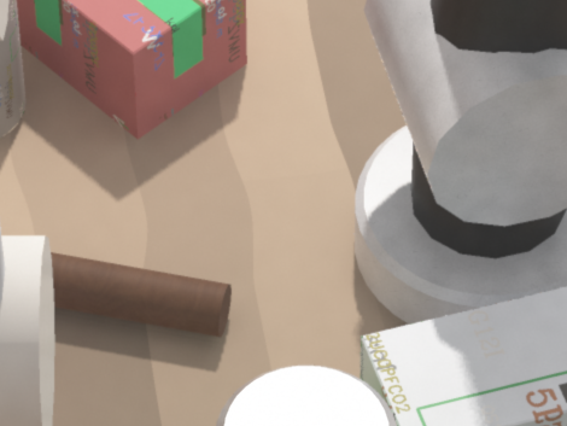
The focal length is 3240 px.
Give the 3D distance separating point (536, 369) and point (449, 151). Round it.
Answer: 0.1 meters.
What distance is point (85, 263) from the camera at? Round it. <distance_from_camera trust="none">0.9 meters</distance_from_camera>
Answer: 1.5 meters.
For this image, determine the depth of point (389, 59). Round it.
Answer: 1.4 meters.
